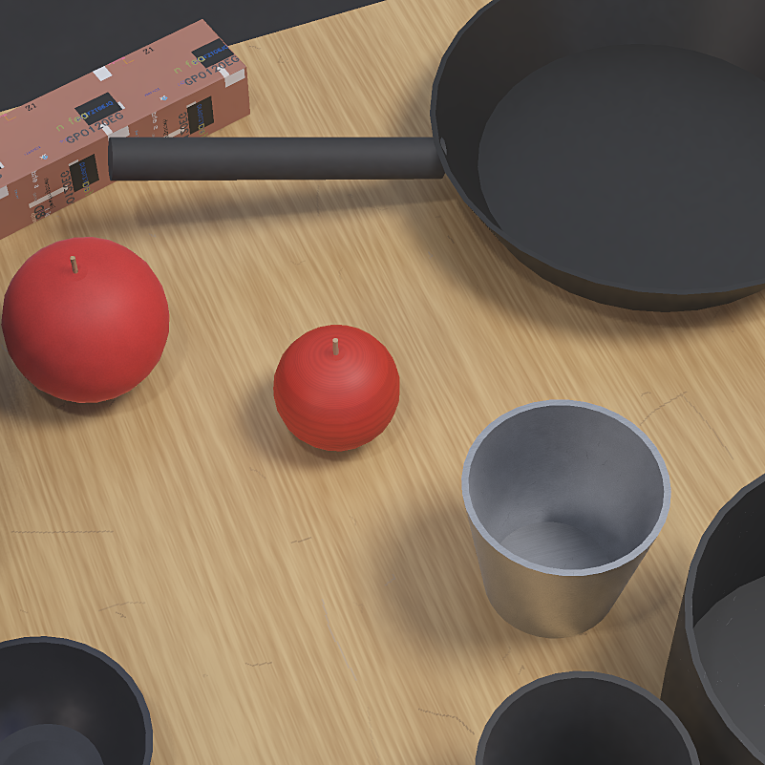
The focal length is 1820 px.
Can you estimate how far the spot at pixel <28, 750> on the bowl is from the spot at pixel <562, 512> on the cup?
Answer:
About 0.267 m.
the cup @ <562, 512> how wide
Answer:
About 0.087 m.
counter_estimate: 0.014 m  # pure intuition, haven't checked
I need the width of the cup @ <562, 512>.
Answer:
About 0.087 m.
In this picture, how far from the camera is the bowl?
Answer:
About 0.798 m.
